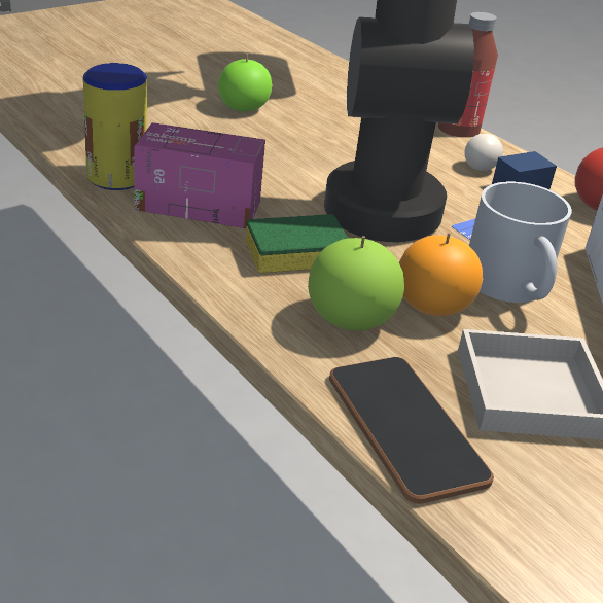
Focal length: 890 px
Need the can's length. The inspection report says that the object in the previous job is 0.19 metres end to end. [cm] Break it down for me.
Distance from the camera ≈ 94.2 cm
Edge pixels: (115, 63), (115, 189)
Size in pixels = 189 − 63 = 126 px
Actual size = distance from the camera × size in pixels ÷ focal length = 94.2 × 126 ÷ 890 = 13.3 cm
